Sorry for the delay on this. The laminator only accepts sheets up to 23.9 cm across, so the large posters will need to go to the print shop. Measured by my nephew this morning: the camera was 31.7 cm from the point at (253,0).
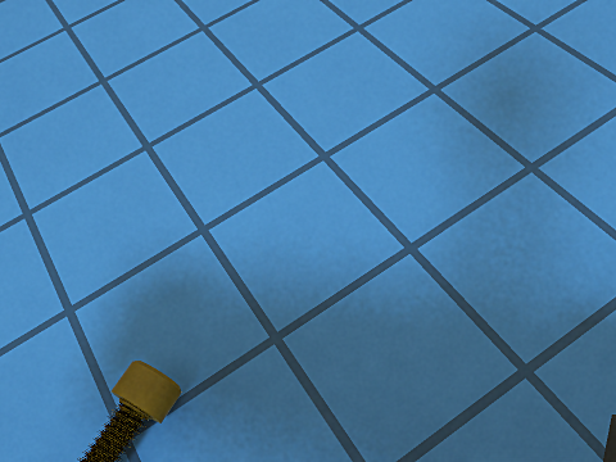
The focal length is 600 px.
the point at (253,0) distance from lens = 31.7 cm
